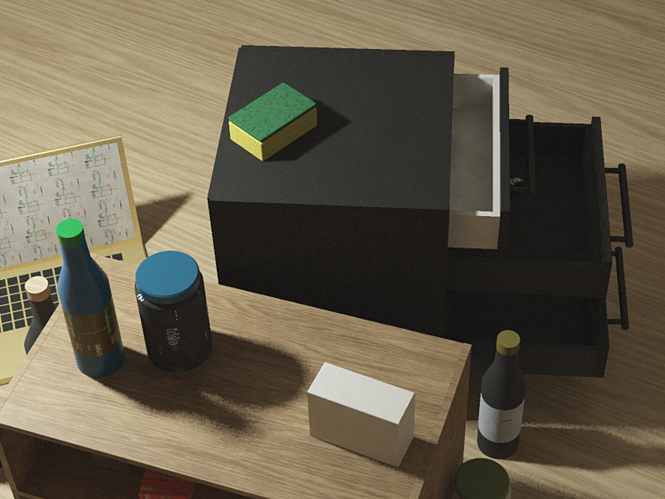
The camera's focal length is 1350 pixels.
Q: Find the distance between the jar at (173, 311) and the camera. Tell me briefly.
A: About 1.57 meters.
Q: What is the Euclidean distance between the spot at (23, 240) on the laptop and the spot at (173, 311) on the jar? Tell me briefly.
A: roughly 0.67 meters
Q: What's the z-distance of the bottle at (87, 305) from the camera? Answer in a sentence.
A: It's 1.56 meters away.
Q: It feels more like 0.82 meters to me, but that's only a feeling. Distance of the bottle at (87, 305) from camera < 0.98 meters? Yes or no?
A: No.
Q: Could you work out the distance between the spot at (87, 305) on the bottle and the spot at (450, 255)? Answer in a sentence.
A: My estimate is 0.53 meters.
